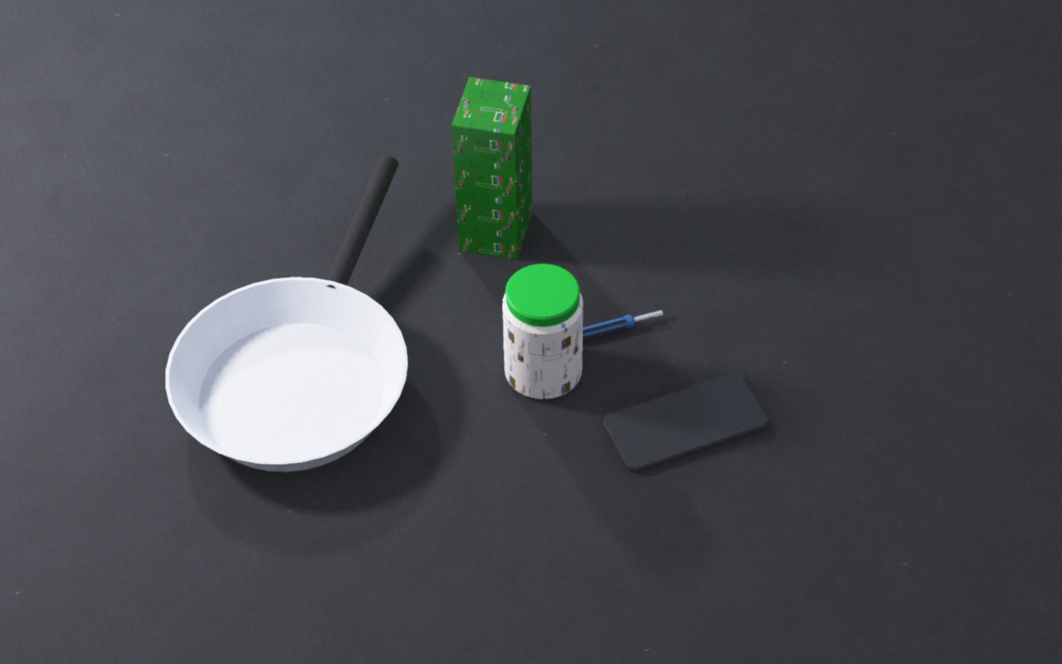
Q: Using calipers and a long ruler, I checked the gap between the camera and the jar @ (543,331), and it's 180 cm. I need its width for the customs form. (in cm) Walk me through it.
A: Depth: about 180.0 cm (given)
Edge pixels: (504, 331), (582, 331)
Size in pixels = 582 - 504 = 78 px
Focal length: about 1860 px
Real size = depth * size in pixels / focal length = 180.0 * 78 / 1860 = 7.5 cm
